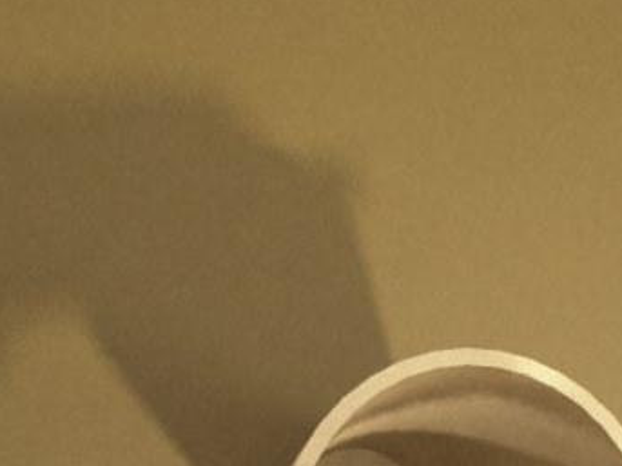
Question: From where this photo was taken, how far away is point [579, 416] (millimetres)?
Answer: The camera is 158 mm from point [579, 416].

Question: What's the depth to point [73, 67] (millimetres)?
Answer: Close to 279 mm.

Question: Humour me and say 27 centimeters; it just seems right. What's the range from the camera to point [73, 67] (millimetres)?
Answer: About 279 mm.

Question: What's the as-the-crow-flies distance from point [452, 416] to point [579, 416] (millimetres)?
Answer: ~41 mm

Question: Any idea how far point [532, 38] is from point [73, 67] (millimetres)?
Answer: It comes to 163 mm.

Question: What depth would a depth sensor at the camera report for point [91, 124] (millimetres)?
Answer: 274 mm or so.

